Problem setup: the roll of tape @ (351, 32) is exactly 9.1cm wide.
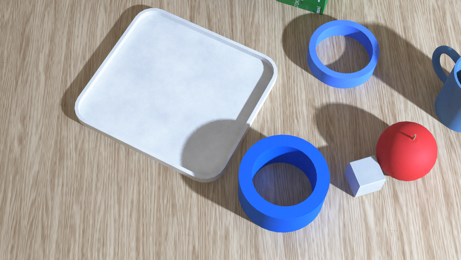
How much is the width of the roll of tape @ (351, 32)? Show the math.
Physical size = 9.1 cm (from the question)
So the width is 9.1 cm.
